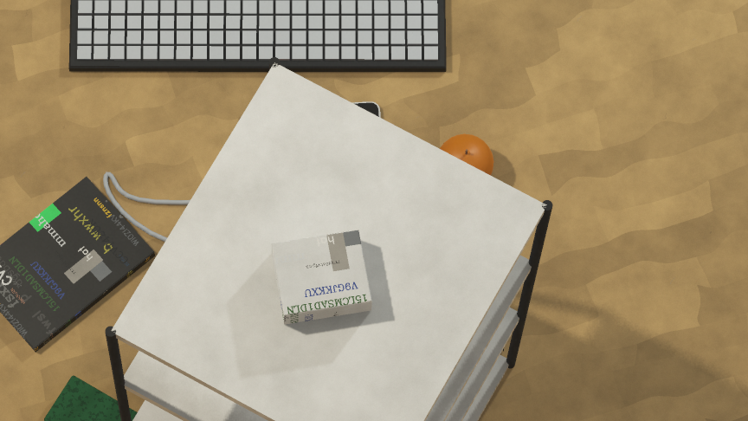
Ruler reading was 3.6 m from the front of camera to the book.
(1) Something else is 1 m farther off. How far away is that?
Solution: 4.6 m
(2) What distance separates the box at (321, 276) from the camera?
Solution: approx. 3.02 m
